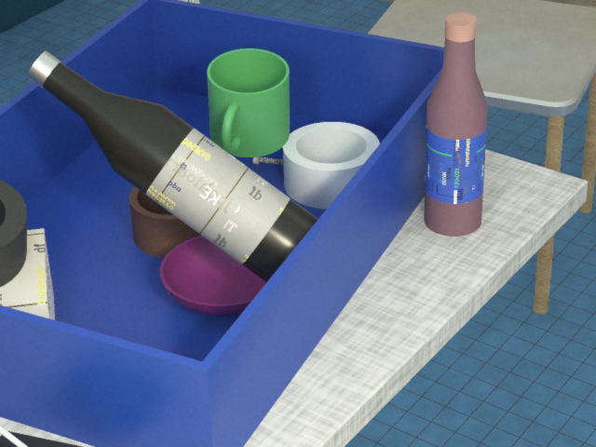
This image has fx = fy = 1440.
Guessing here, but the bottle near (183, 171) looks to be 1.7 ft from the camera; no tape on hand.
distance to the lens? 4.2 ft
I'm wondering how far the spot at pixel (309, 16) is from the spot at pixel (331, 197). 8.1 ft
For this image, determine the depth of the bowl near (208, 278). 4.7 ft
